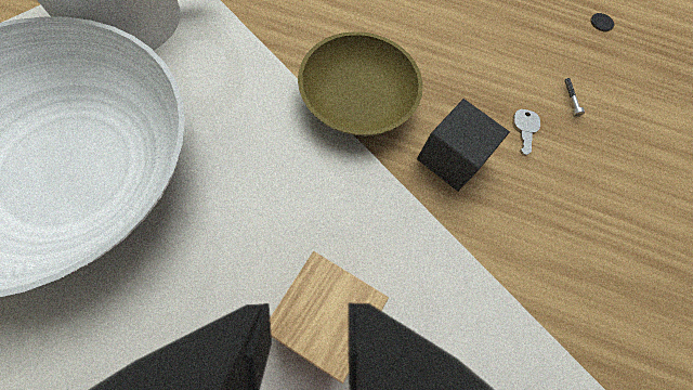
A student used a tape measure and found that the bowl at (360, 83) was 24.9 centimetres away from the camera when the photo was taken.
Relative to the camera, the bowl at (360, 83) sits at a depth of 24.9 centimetres.
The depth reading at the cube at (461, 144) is 20.5 centimetres.
